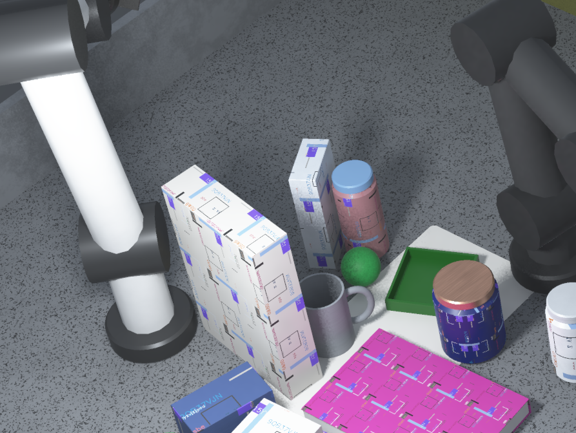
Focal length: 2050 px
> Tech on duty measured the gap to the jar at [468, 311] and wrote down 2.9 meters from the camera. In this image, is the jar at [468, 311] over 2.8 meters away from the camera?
yes
